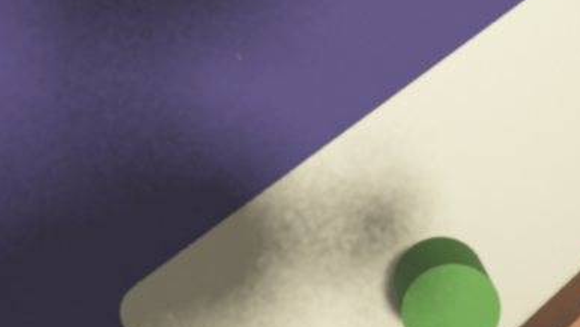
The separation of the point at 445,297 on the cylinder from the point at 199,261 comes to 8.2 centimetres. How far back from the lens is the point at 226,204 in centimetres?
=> 32.3 centimetres
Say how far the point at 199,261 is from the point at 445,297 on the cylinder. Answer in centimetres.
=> 8.2 centimetres
